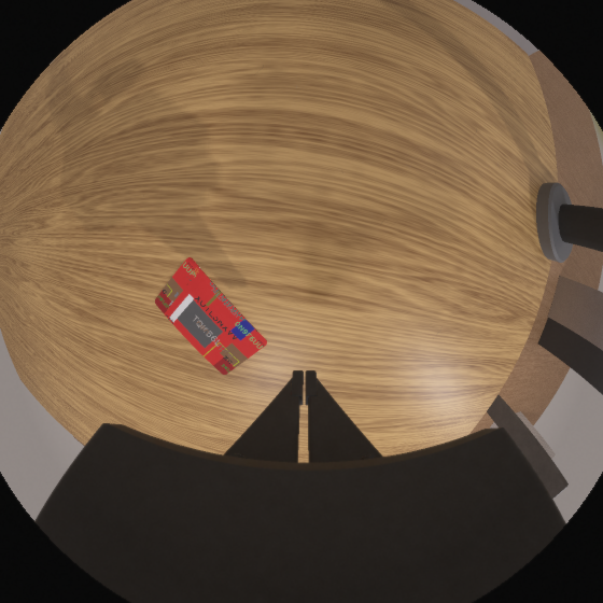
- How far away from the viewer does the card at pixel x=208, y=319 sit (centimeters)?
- approx. 15 centimetres
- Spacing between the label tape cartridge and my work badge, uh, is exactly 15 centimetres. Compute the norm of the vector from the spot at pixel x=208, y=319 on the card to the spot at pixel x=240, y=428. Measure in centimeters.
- approx. 12.5 centimetres
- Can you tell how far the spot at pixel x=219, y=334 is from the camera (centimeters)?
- approx. 15.4 centimetres
